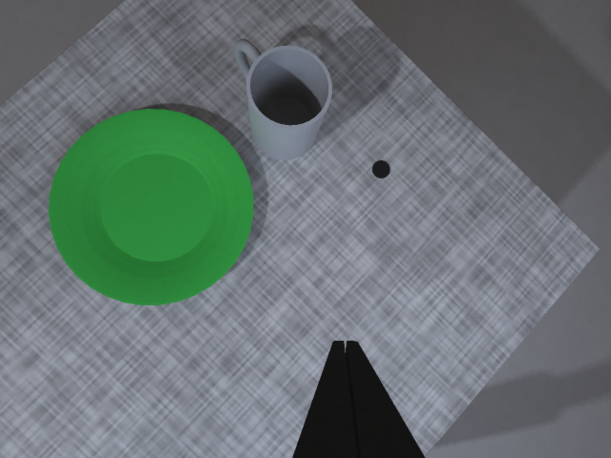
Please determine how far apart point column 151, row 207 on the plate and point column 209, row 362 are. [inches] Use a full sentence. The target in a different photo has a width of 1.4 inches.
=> The vector from point column 151, row 207 on the plate to point column 209, row 362 has a length of 6.3 inches.
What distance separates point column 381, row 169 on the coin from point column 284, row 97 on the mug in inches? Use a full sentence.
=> The 3D distance between point column 381, row 169 on the coin and point column 284, row 97 on the mug comes to 4.9 inches.
